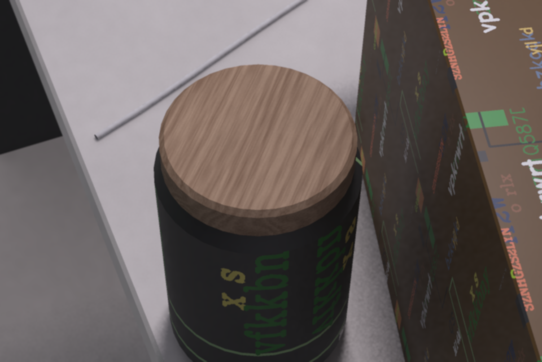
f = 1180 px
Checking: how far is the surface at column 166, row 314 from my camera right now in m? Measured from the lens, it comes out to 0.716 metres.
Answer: 0.716 metres.
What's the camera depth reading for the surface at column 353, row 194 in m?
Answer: Approximately 0.59 metres.
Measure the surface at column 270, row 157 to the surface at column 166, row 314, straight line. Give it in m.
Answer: Approximately 0.182 metres.
